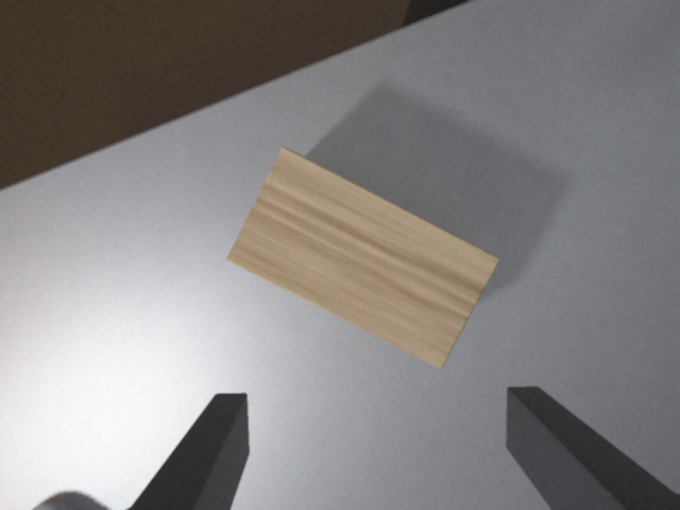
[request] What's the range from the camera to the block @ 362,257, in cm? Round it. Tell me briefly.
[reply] The block @ 362,257 is at a depth of 23 cm.
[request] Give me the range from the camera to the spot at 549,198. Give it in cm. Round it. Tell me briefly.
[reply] In camera coordinates, the spot at 549,198 has a depth of 30 cm.
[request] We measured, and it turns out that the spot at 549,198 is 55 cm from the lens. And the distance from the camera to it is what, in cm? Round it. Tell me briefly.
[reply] The camera sees the spot at 549,198 at a depth of 55 cm.
